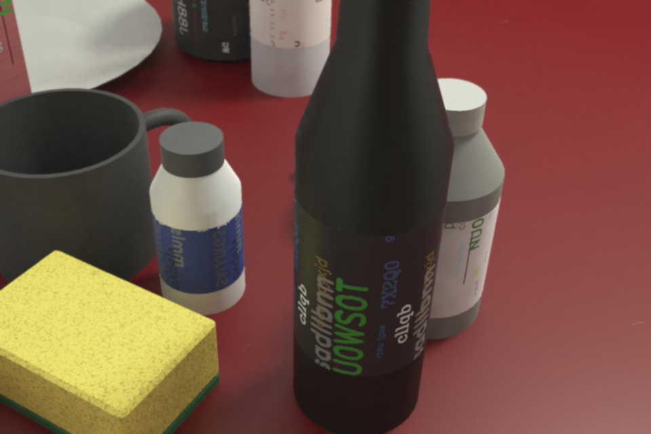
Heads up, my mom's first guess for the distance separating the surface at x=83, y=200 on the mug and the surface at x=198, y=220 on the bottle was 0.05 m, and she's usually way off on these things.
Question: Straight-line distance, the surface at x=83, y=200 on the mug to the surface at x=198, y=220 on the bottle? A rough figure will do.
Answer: 0.06 m

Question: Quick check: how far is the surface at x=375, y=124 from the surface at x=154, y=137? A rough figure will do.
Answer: 0.32 m

